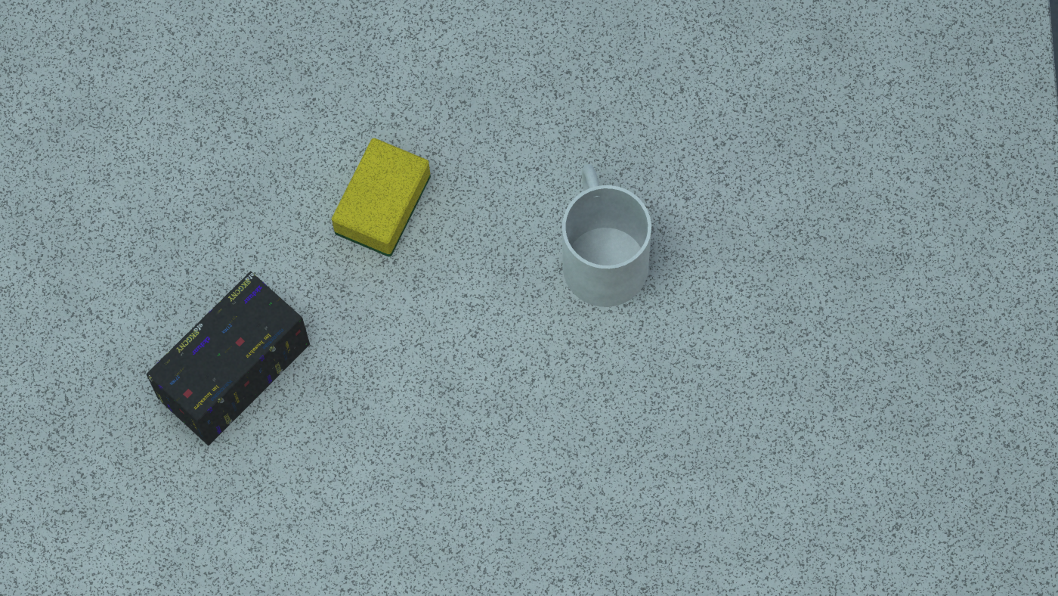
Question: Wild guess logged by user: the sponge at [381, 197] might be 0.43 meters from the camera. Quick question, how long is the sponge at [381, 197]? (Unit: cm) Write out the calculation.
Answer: Depth ≈ 251.4 cm
Edges: (358, 243), (404, 150)
Size in the image = √((404 − 358)² + (243 − 150)²) = 104 px
Focal length ≈ 2790 px
Real size = depth × size in the image / focal length = 251.4 × 104 / 2790 = 9.4 cm
